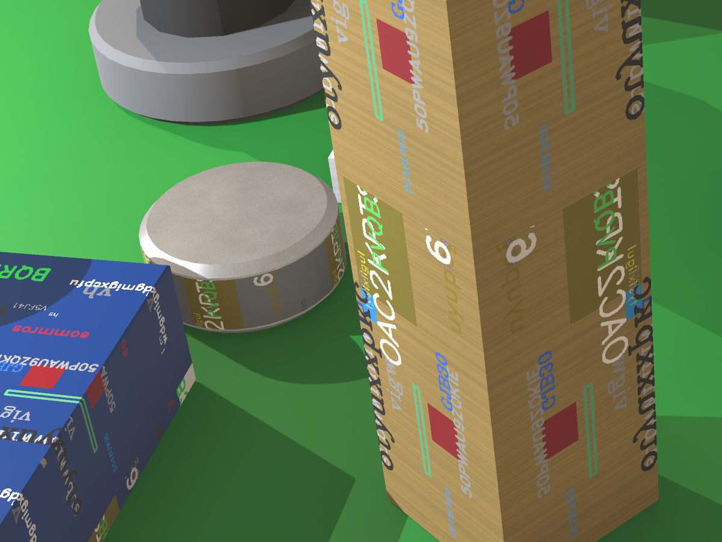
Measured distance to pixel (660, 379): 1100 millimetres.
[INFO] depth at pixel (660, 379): 1100 millimetres
